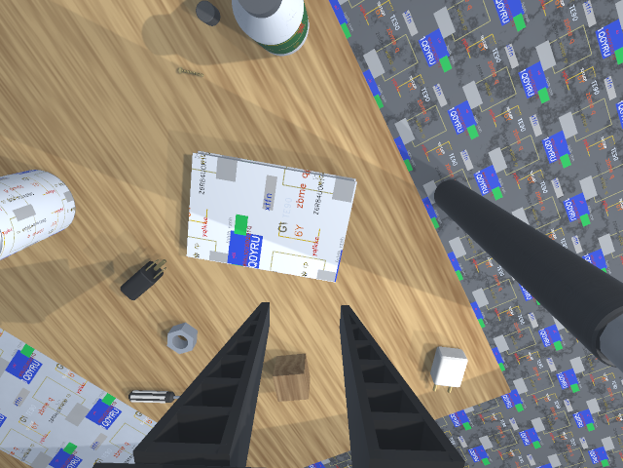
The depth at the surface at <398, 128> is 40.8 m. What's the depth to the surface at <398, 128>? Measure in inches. That 40.8 m doesn't fit this picture. I'd estimate 40.8 in.
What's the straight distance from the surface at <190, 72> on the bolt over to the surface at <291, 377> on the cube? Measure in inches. Roughly 14.1 in.
